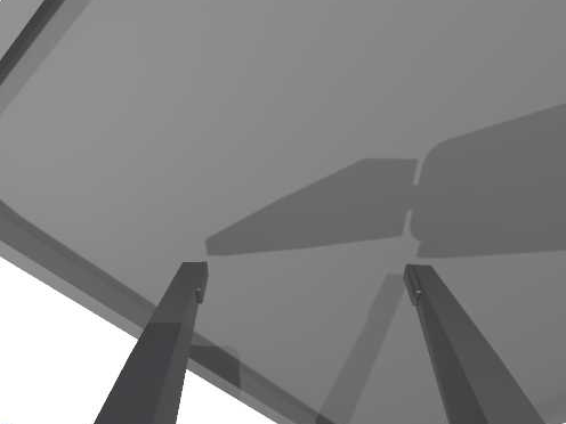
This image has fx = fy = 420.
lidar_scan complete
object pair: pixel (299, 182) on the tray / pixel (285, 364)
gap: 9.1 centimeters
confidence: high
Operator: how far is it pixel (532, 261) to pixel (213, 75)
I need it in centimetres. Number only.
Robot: 12.4
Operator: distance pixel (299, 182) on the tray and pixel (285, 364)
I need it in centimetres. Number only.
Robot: 9.1
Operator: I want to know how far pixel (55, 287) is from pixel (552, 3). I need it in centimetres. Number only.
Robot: 16.7
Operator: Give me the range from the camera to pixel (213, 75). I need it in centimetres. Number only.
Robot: 11.2
